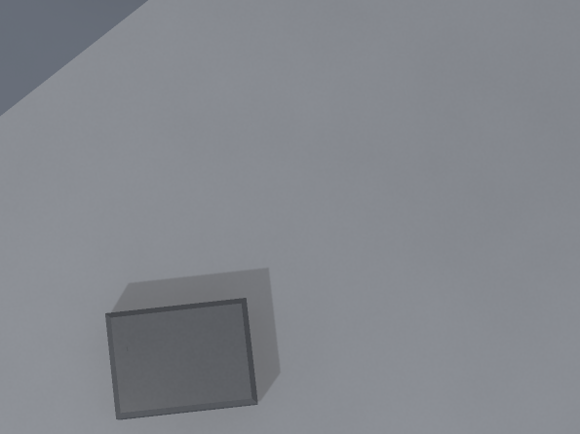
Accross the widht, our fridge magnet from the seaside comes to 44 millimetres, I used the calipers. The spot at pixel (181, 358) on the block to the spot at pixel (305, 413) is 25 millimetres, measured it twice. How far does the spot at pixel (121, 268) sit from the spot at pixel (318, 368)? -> ~39 millimetres.
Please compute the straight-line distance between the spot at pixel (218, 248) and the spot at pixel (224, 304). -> ~14 millimetres.
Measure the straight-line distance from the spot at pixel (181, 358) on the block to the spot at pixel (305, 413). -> 25 millimetres.
